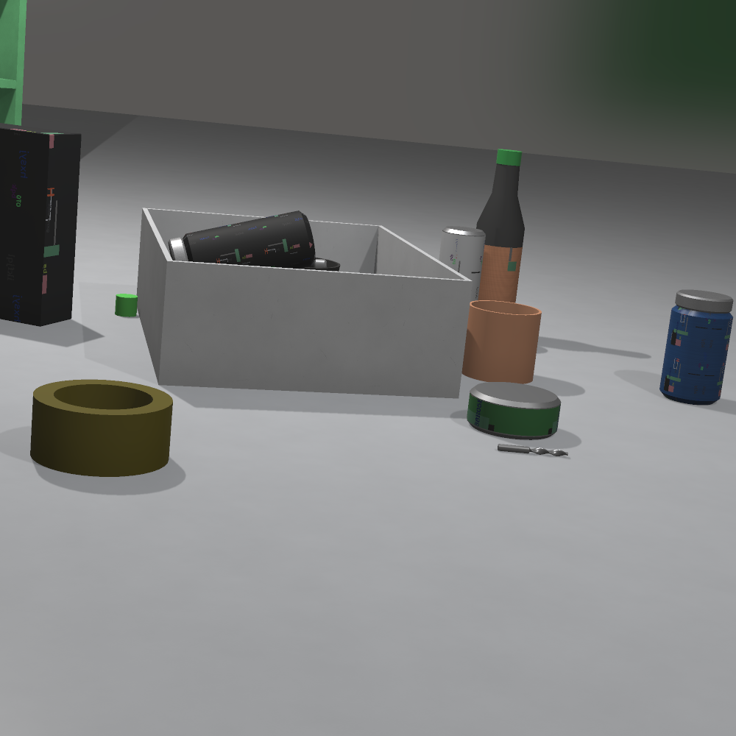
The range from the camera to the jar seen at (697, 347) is 5 ft.
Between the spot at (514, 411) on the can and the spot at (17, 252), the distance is 2 ft.
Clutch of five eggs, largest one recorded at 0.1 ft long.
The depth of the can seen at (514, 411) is 4 ft.
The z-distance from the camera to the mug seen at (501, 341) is 5 ft.
